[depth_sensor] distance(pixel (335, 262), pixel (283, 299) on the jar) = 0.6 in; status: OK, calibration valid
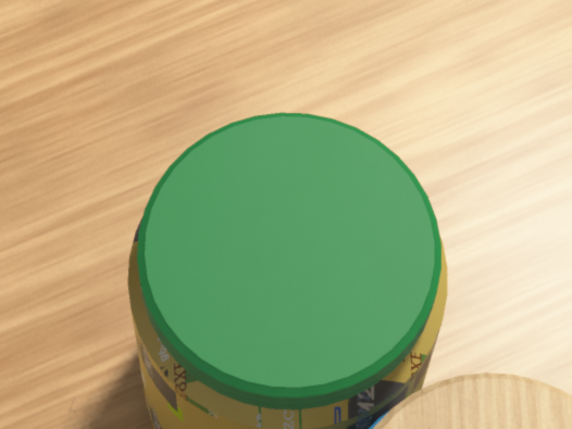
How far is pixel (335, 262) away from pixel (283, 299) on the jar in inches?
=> 0.6 in
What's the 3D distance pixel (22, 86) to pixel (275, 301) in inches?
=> 6.7 in
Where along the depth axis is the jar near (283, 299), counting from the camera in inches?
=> 17.6 in
